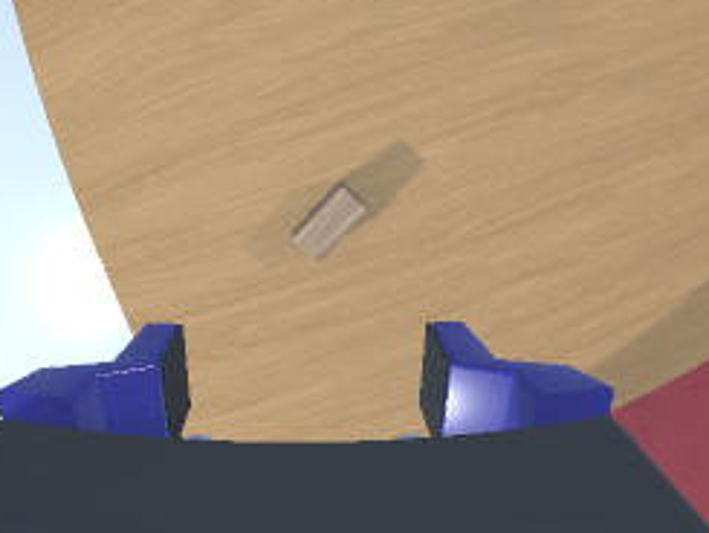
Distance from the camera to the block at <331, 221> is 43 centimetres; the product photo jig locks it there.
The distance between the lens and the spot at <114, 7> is 40 centimetres.
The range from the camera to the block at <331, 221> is 43 centimetres.
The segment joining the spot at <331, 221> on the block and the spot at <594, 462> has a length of 35 centimetres.
